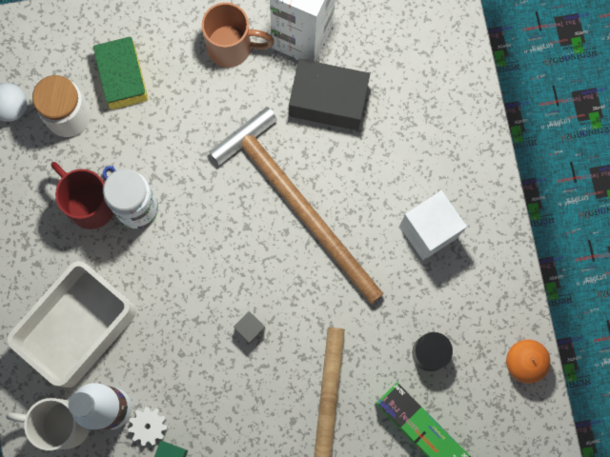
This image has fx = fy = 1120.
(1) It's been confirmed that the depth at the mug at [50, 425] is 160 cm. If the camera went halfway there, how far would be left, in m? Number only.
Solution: 0.8
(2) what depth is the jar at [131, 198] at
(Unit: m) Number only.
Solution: 1.53
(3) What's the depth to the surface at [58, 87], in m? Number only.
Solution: 1.59
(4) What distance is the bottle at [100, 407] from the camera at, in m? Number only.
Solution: 1.43
